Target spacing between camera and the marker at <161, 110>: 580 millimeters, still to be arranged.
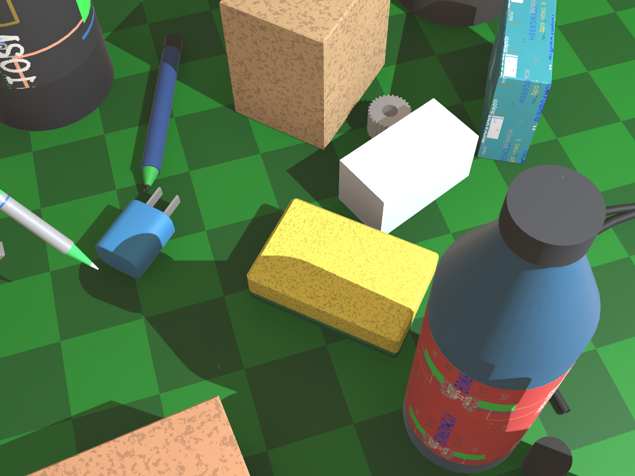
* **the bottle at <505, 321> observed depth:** 260 millimeters
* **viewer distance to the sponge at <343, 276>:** 415 millimeters
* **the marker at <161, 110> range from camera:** 495 millimeters
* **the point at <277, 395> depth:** 406 millimeters
